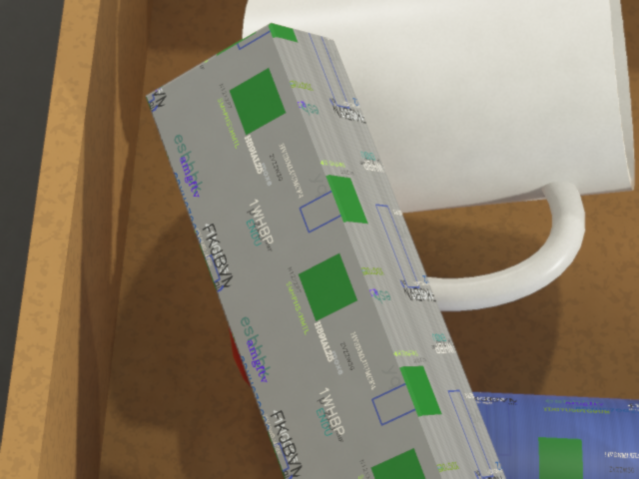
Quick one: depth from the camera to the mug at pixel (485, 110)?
Around 23 in.
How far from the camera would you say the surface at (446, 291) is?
Around 24 in.
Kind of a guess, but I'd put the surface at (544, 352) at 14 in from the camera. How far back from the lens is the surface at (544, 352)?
Around 26 in.
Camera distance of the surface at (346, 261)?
Around 21 in.
